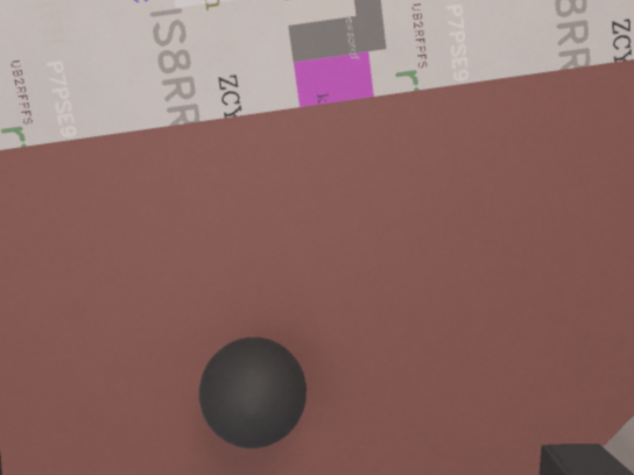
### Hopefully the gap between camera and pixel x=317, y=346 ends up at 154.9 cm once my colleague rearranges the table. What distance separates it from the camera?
26.8 cm.

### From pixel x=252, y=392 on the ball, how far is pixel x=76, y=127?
12.6 cm.

